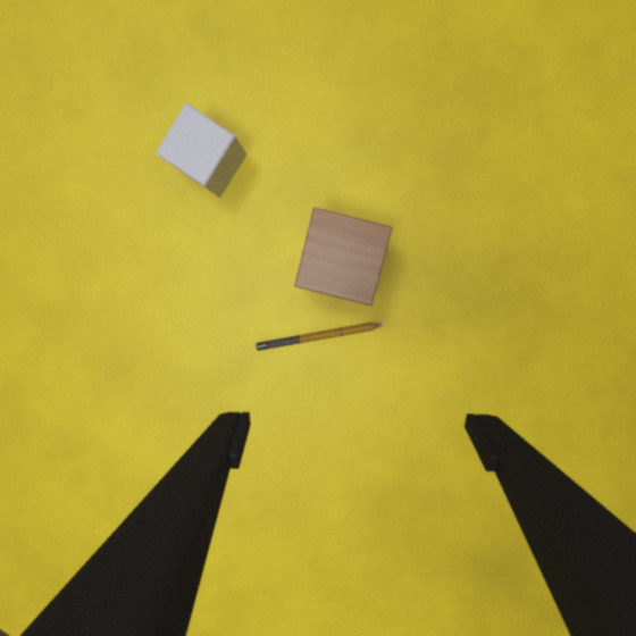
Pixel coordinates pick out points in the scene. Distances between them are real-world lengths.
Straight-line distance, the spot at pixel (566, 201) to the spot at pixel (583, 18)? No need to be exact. Just about 5 inches.
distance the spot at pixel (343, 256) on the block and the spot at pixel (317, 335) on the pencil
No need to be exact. They're about 3 inches apart.
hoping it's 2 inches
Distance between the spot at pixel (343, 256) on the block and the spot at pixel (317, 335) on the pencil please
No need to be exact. 3 inches
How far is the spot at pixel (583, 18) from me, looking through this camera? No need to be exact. I'd estimate 11 inches.
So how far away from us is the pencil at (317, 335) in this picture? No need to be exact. Maybe 12 inches.
